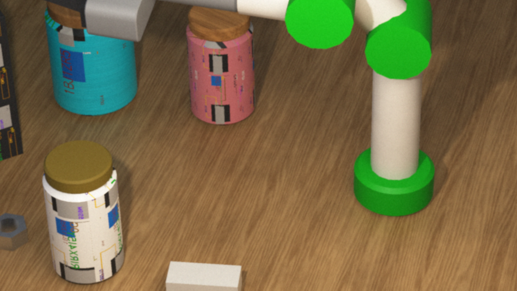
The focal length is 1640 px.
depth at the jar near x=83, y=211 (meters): 1.44
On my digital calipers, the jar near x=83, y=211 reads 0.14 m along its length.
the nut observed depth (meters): 1.64
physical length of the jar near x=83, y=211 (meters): 0.14
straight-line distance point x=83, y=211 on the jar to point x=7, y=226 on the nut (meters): 0.15
